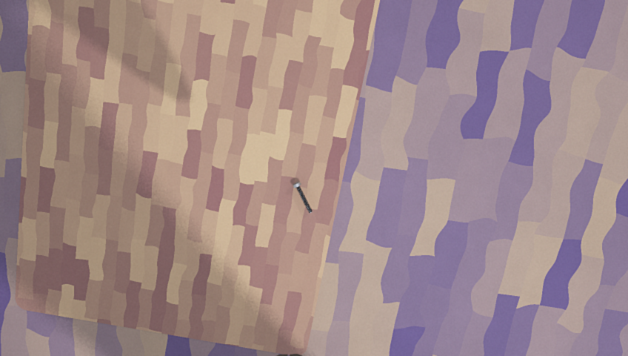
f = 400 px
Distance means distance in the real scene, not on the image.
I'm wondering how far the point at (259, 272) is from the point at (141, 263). 8.1 cm.
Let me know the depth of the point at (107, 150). 25.6 cm.
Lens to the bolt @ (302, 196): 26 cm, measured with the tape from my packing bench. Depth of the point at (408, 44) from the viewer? 24.6 cm.
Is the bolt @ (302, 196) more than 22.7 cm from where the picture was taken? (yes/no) Yes.
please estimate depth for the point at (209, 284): 27.6 cm.
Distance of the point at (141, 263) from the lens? 27.3 cm.
